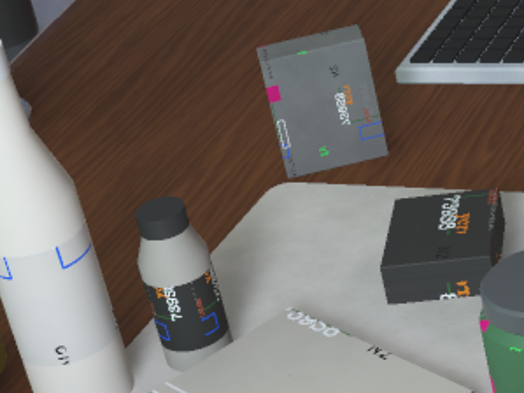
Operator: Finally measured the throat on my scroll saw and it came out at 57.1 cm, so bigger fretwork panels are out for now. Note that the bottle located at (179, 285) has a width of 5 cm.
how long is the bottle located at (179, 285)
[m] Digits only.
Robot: 0.121
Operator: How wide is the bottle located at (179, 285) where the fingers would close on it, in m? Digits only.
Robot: 0.05
